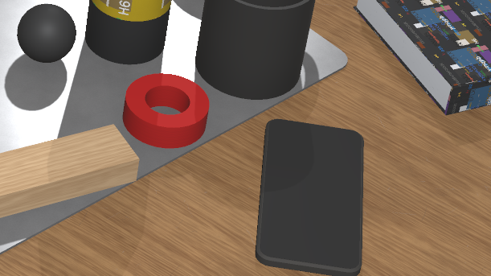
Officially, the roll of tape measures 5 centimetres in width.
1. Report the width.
5 centimetres
